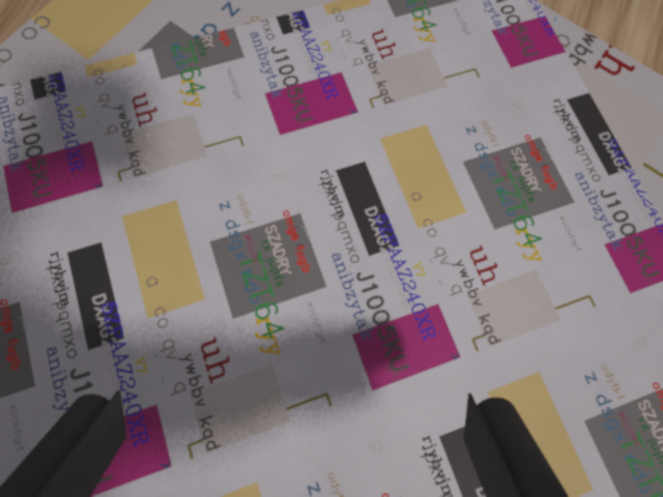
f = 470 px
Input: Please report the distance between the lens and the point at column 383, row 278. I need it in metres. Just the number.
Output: 0.164
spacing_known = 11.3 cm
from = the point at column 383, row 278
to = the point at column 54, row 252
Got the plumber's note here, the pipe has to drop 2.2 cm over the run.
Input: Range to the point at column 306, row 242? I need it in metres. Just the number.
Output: 0.166
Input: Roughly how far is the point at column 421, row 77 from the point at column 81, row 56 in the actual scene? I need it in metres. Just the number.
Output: 0.133
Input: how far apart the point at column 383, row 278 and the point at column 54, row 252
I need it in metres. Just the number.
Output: 0.113
